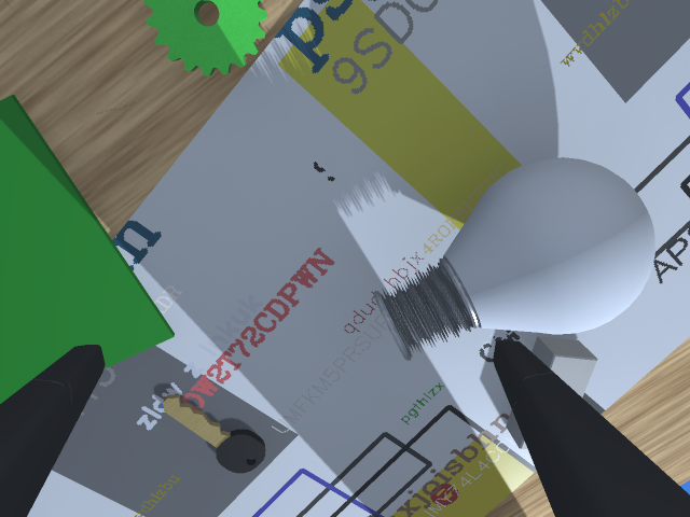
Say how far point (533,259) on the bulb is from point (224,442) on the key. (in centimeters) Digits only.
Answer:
14
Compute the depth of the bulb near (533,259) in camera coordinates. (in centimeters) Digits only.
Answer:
14.9
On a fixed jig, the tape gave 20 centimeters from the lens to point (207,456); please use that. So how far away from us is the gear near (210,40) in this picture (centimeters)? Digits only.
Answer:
14.1
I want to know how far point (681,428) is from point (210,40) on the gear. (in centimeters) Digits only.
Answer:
23.5
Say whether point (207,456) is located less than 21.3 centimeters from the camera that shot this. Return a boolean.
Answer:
true
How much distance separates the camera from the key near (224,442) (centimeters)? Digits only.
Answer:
19.5
